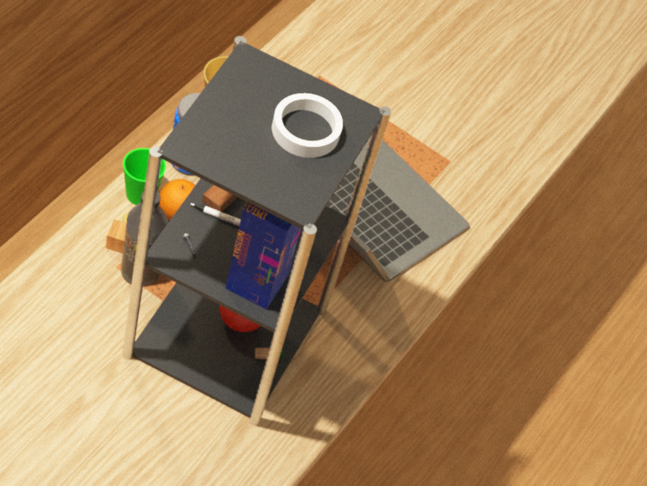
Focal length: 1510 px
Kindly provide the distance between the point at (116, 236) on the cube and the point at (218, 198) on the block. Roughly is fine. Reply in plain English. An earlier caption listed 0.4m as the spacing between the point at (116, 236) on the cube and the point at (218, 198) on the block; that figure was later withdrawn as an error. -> Looks like 0.3m.
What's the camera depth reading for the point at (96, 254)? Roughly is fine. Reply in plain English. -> It's about 2.5m away.
